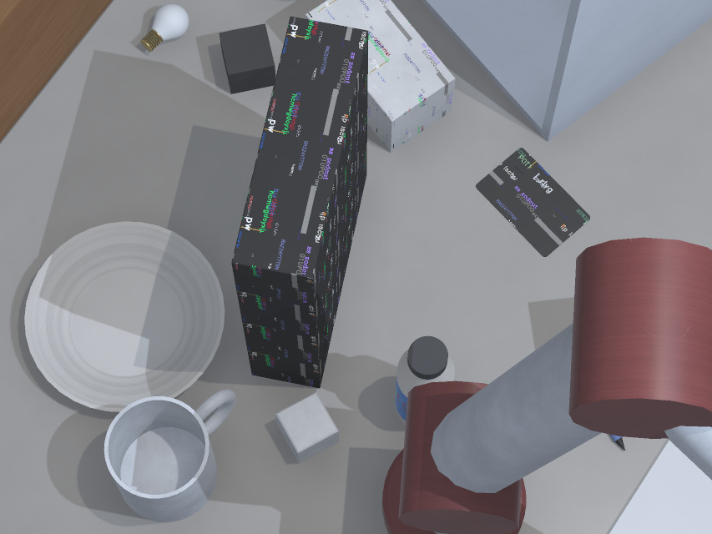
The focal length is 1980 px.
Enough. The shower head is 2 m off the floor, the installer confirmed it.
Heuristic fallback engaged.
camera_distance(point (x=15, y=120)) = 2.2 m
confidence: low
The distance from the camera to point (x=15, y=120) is 2.1 m.
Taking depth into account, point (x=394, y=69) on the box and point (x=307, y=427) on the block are 0.3 m apart.
